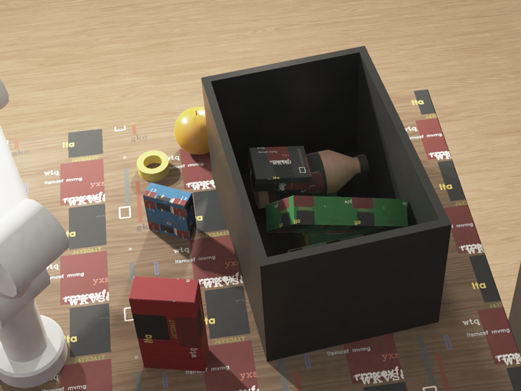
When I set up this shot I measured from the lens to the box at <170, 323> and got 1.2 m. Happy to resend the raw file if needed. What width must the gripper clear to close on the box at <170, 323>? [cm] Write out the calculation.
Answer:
Distance from the camera ~ 120.0 cm (your figure)
Opposite edges: (135, 328), (204, 318)
Size in the image = sqrt((204 - 135)**2 + (328 - 318)**2) = 70 px
Focal length ~ 1070 px
True size = distance from the camera * size in the image / focal length = 120.0 * 70 / 1070 = 7.9 cm
